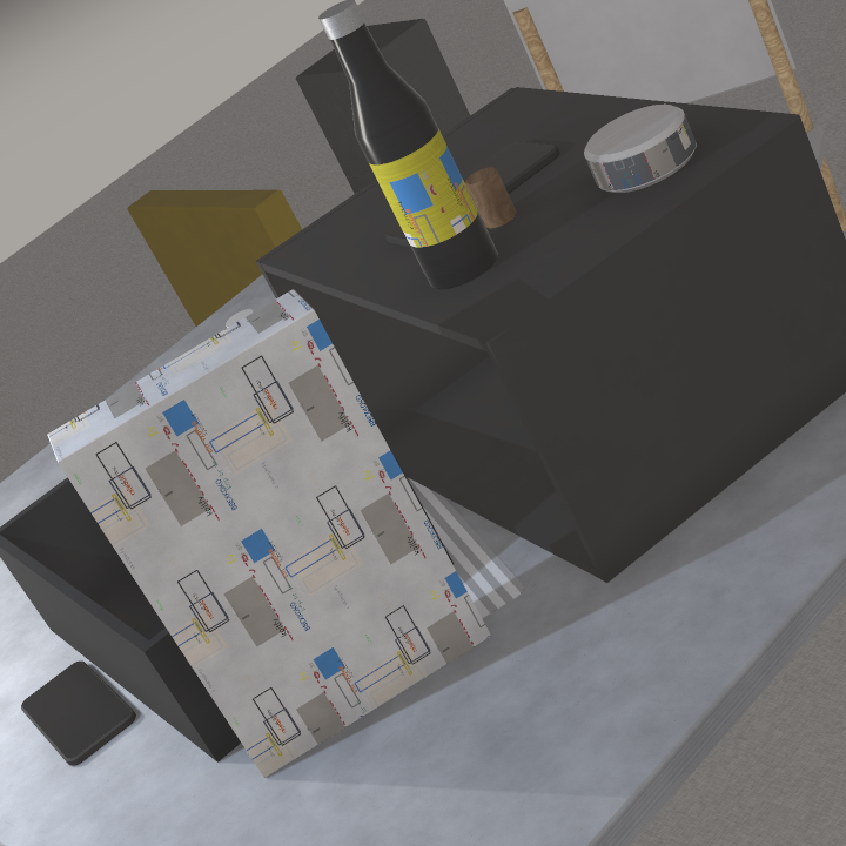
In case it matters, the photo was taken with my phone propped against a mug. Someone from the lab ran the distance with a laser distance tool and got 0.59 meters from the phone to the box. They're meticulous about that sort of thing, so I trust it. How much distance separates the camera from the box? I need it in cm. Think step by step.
Depth ≈ 59.0 cm, as given
No estimate is needed, so the answer is 59.0 cm.
